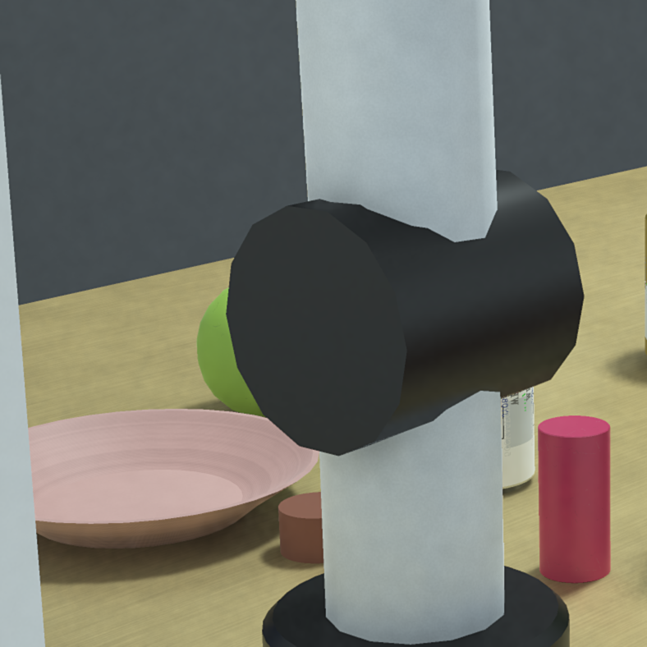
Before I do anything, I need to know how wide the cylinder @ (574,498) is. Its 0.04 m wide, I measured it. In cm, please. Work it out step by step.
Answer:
Physical size = 4.0 cm (as stated)
Answer: 4.0 cm
